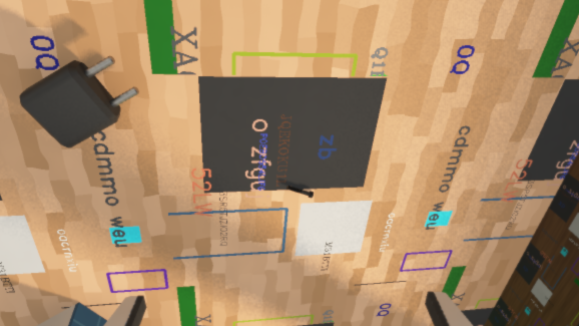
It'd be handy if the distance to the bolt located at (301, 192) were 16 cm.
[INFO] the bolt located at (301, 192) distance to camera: 26 cm
